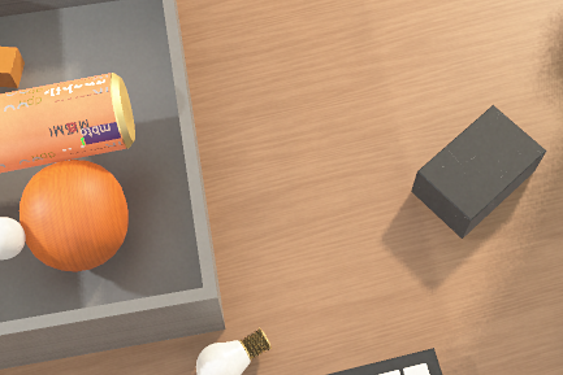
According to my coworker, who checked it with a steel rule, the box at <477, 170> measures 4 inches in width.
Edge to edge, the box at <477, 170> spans 4 inches.
